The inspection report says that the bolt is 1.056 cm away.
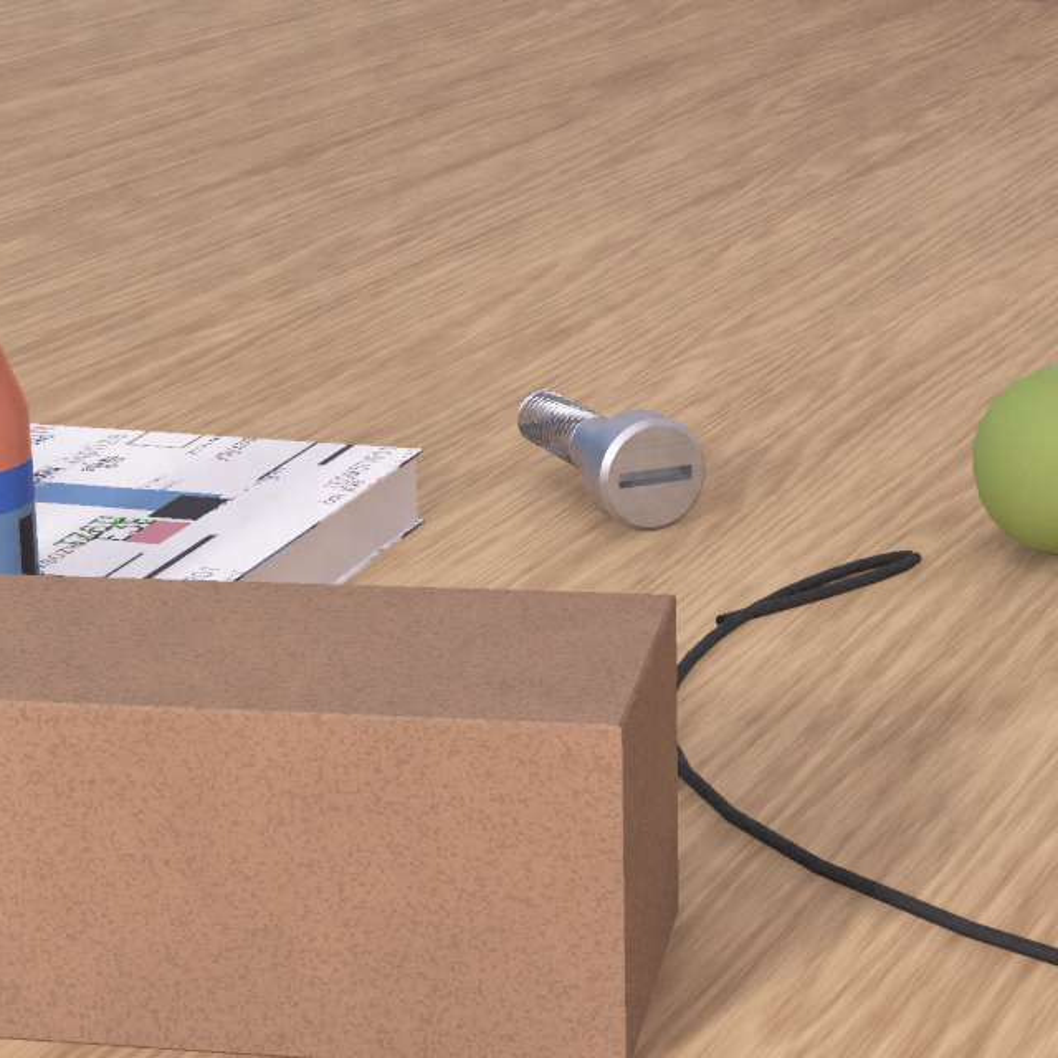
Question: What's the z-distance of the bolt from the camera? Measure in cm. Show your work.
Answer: 1.056 cm can't be right, so I'll go by the picture.
Actual size ≈ 3.1 cm
Edges: (587, 494), (630, 410)
Apparent size = √((630 - 587)² + (494 - 410)²) = 94 px
Focal length ≈ 3250 px
Depth = focal length × actual size / apparent size = 3250 × 3.1 / 94 = 107.2 cm
